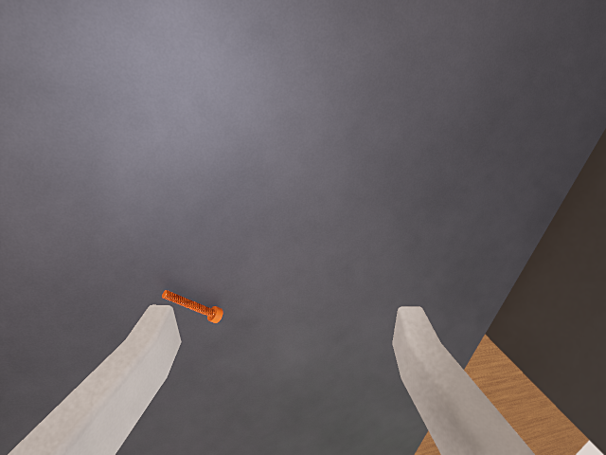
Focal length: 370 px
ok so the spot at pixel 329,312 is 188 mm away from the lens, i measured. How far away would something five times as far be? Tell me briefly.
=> That would be 940 mm.
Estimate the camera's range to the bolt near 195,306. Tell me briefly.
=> It's 152 mm away.
